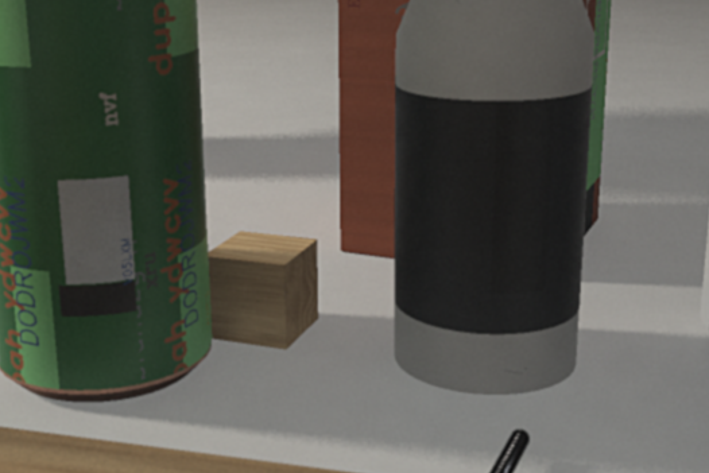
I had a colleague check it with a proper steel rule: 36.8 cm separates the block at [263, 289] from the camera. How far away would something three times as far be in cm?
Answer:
110.4 cm
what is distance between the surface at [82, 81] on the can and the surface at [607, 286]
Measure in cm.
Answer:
22.5 cm
